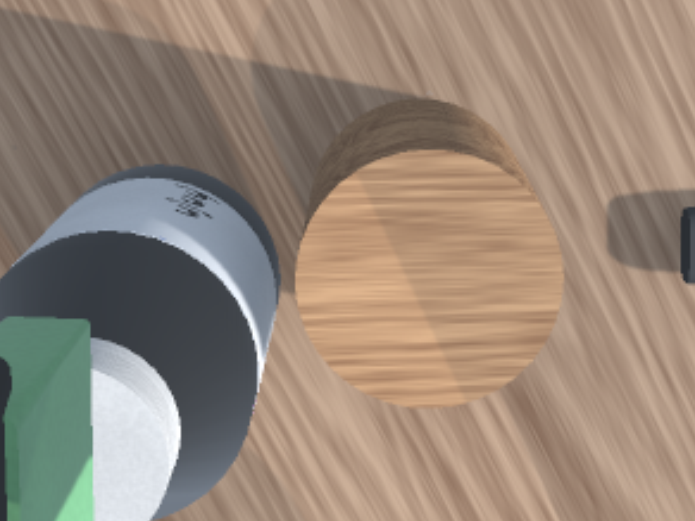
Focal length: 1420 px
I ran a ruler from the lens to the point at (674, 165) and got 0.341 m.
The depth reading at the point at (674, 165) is 0.341 m.
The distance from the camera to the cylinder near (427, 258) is 0.276 m.
